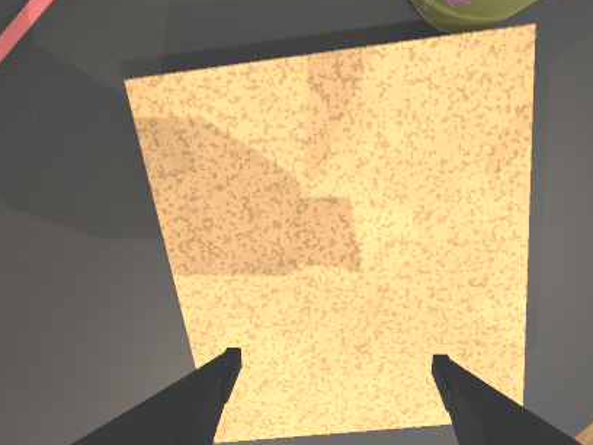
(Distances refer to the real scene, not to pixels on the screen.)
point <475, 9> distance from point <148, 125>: 163 mm.
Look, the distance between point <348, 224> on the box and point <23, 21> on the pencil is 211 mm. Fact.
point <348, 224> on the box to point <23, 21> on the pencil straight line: 211 mm.
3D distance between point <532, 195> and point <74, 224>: 296 mm.
